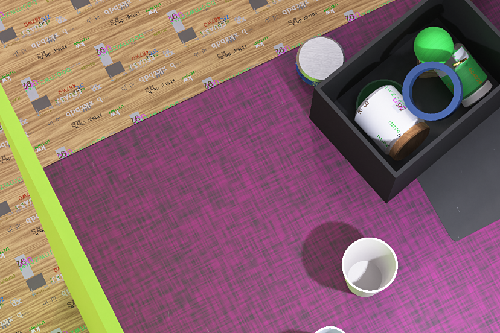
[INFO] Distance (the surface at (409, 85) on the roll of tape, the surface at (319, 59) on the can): 0.2 m.
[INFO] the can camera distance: 3.06 m.
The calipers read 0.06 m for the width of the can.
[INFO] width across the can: 0.06 m.
